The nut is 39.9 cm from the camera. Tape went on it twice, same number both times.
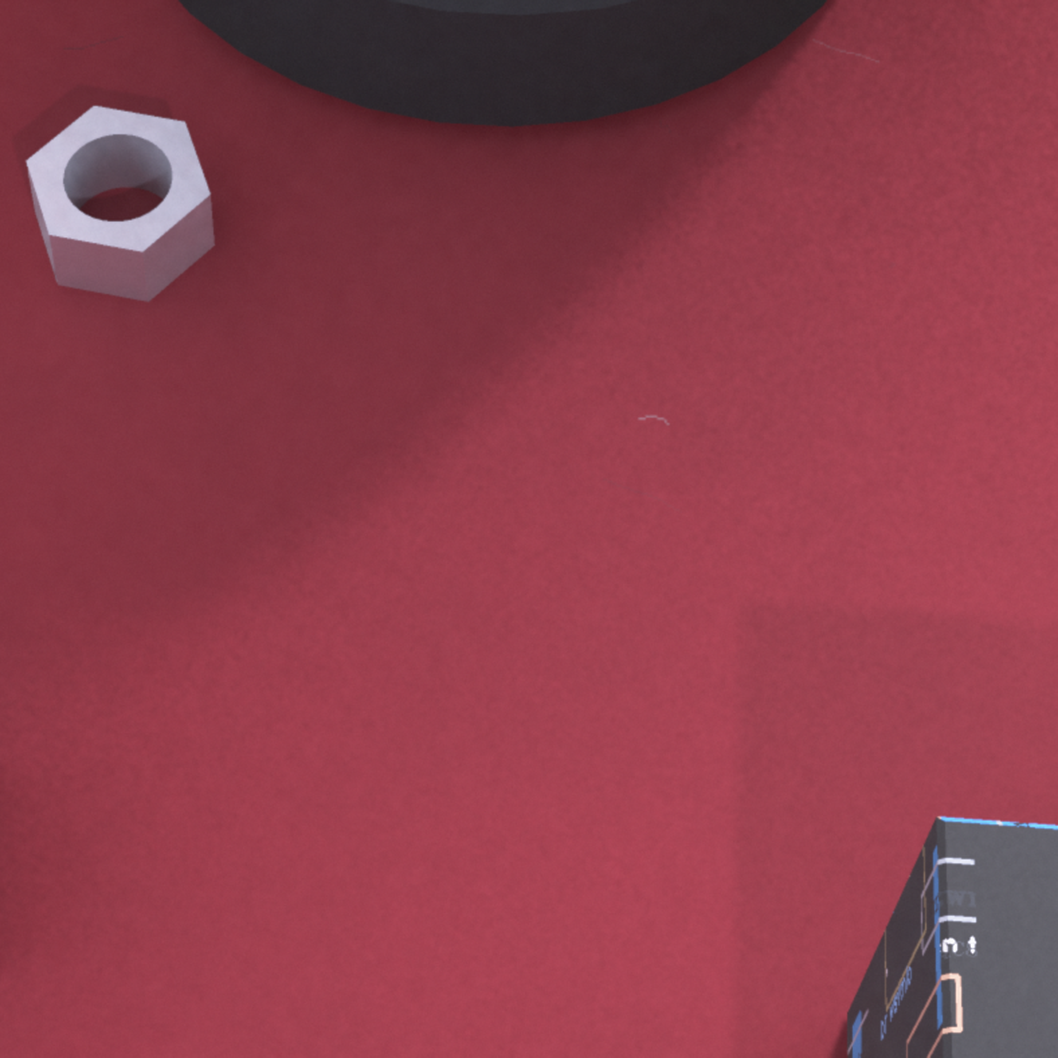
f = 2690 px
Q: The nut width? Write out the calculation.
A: Depth = 39.9 cm (your figure)
Edge pixels: (40, 228), (203, 178)
Size in pixels = √((203 - 40)² + (228 - 178)²) = 170 px
Physical size = depth · size in pixels / focal length = 39.9 · 170 / 2690 = 2.5 cm
